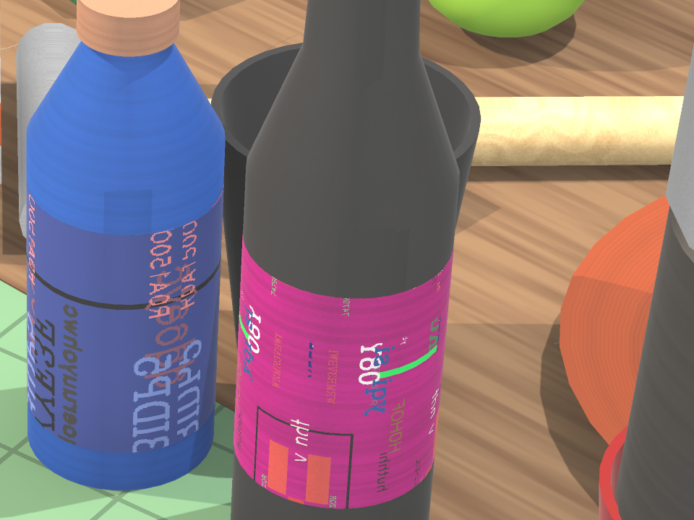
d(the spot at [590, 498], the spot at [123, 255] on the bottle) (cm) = 17.2
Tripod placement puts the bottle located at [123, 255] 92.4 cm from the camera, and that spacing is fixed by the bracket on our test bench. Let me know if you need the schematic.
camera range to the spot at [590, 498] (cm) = 98.4
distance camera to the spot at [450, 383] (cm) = 102.8
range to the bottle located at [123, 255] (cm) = 92.4
